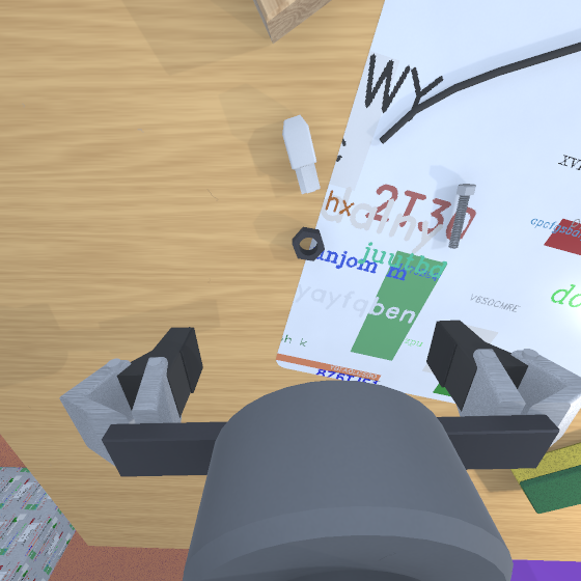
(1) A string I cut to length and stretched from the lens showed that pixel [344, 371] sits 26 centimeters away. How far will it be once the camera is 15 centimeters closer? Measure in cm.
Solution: 11
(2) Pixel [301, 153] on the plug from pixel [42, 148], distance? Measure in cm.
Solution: 16
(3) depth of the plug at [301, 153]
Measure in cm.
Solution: 16.1
